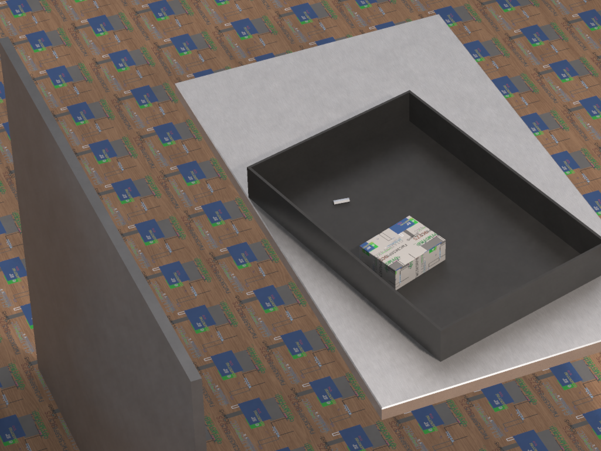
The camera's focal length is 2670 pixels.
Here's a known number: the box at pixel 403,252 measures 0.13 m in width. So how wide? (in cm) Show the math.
Physical span ≈ 13.0 cm (as stated)
So the width is 13.0 cm.
